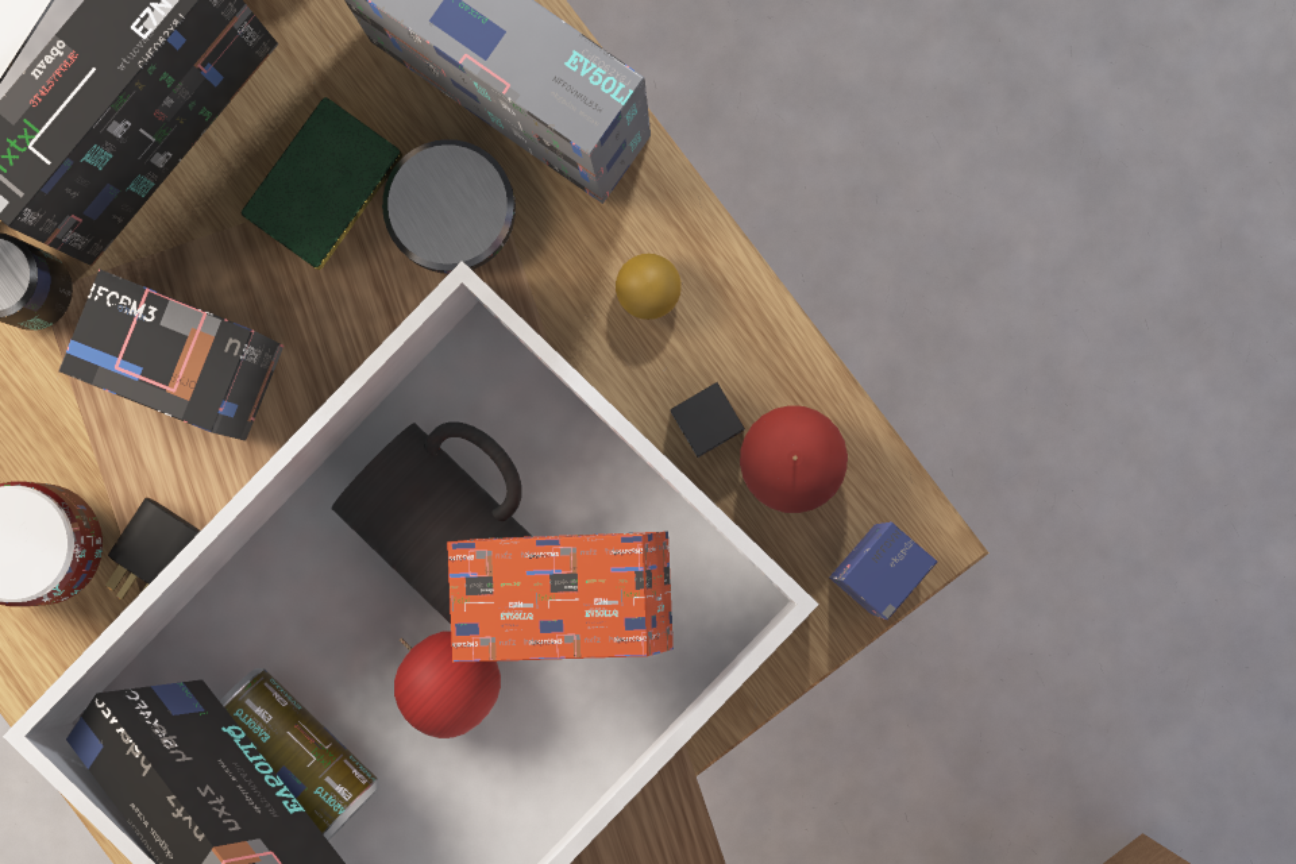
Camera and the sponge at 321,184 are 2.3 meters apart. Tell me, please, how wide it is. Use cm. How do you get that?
Depth: about 230.0 cm (as stated)
Endpoints: (283, 155), (360, 211)
Apparent span = sqrt((360 - 283)^2 + (211 - 155)^2) = 95 px
Focal length: about 3600 px
Real span = depth * apparent span / focal length = 230.0 * 95 / 3600 = 6.1 cm
